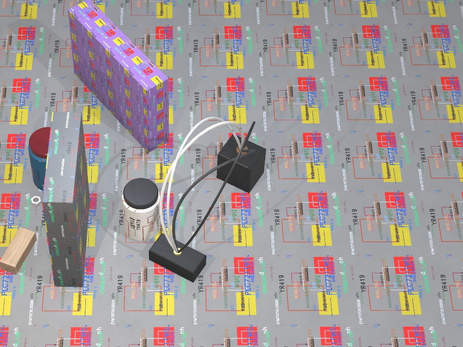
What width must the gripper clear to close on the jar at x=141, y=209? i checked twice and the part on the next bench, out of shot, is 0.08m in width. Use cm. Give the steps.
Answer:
Depth ≈ 238.4 cm
Edge pixels: (122, 209), (158, 209)
Size in pixels = 158 − 122 = 36 px
Focal length ≈ 1200 px
Actual size = depth × size in pixels / focal length = 238.4 × 36 / 1200 = 7.2 cm
